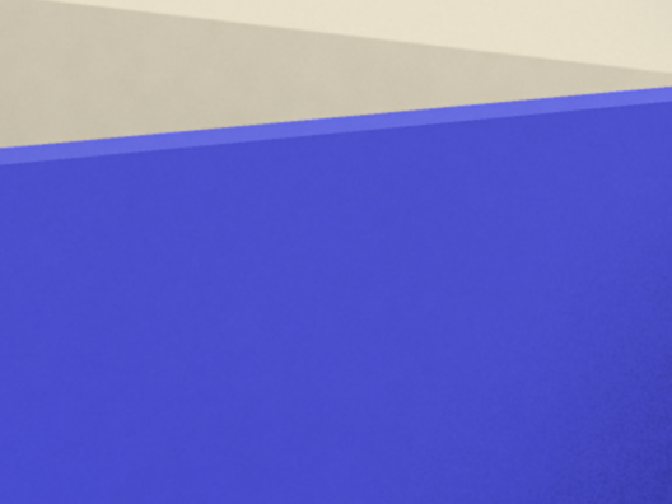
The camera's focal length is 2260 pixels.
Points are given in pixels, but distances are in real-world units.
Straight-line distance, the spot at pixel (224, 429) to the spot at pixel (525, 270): 3.7 centimeters.
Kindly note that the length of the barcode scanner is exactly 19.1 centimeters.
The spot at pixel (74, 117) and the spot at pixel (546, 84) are 107.7 centimeters apart.
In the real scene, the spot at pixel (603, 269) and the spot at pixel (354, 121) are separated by 3.4 centimeters, point to point.
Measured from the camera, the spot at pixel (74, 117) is 484.6 centimeters away.
